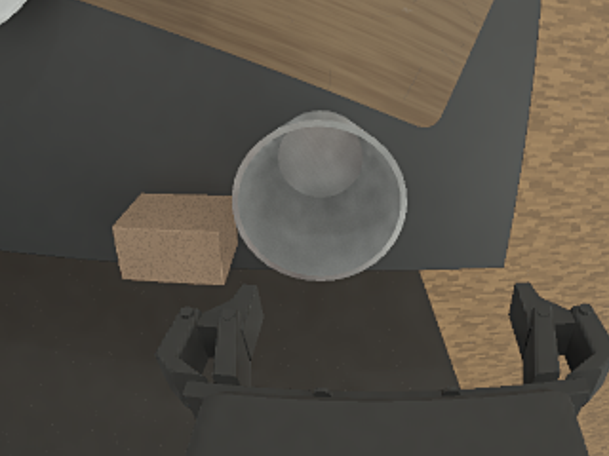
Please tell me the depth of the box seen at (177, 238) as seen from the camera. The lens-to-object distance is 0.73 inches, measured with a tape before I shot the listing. That 0.73 inches doesn't fit this picture. I'd estimate 10.5 inches.
